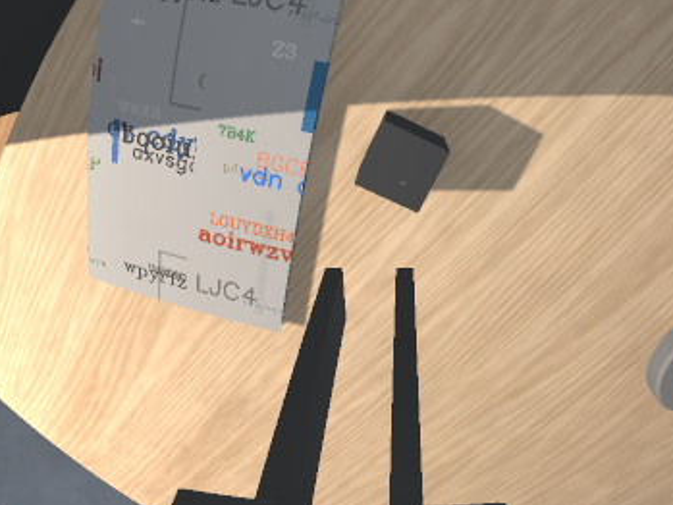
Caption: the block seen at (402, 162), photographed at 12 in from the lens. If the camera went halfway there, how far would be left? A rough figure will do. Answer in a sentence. That comes to 6 in.
